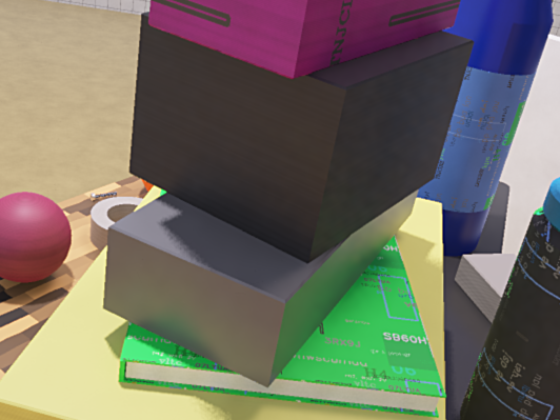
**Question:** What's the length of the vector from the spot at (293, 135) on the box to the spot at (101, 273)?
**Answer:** 12.8 centimeters

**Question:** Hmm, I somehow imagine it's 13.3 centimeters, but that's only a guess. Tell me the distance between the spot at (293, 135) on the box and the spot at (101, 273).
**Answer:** 12.8 centimeters

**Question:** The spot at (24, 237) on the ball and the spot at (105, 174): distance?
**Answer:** 160 centimeters

